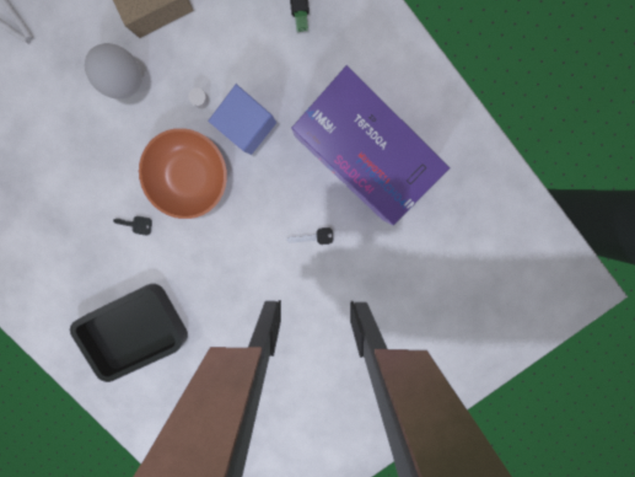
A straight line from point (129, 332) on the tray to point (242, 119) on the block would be 27.2 cm long.
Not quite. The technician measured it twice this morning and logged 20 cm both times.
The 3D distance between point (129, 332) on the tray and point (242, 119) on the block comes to 20 cm.
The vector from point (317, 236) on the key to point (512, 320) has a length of 17.4 cm.
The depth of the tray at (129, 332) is 28 cm.
